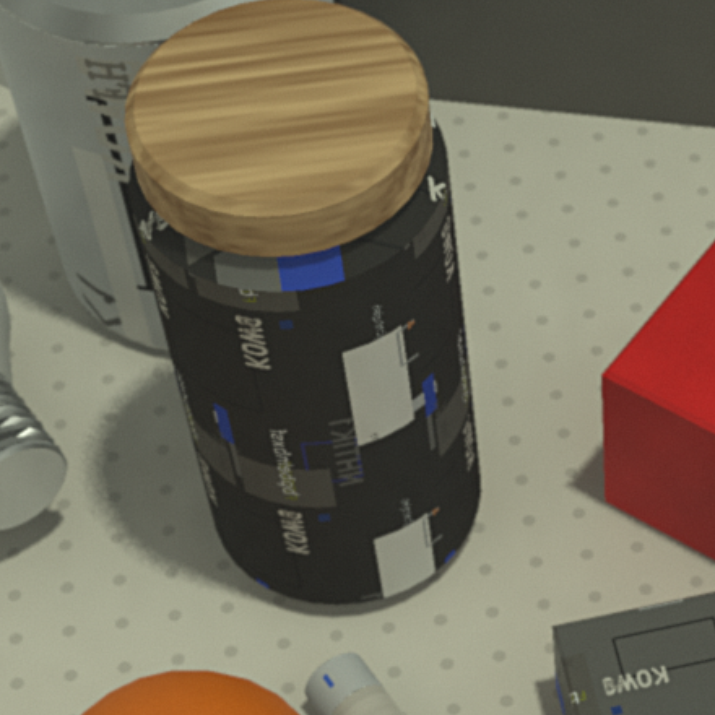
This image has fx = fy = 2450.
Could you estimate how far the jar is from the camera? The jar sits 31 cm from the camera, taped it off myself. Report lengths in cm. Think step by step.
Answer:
Distance from the camera ≈ 31.0 cm, as given
No estimate is needed, so the answer is 31.0 cm.
